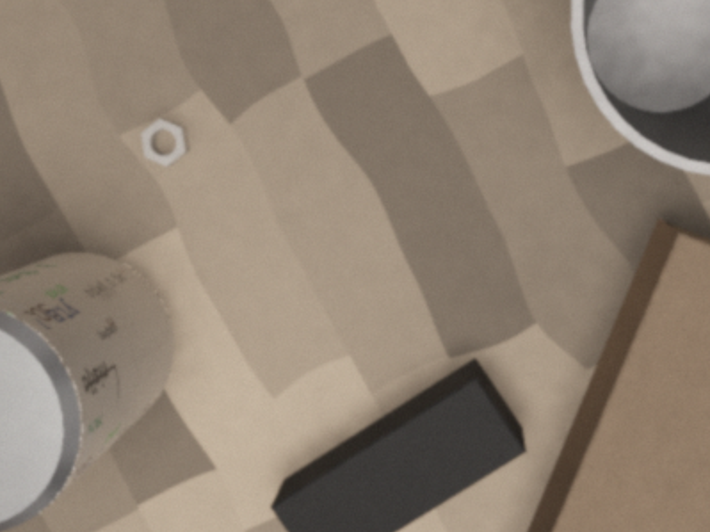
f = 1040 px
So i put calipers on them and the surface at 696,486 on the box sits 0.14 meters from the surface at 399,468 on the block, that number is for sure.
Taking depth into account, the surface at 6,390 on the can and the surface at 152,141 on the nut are 0.164 meters apart.
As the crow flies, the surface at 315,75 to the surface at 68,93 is 0.128 meters.
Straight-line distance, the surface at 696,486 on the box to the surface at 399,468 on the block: 0.14 meters.
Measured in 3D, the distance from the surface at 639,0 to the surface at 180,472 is 0.339 meters.
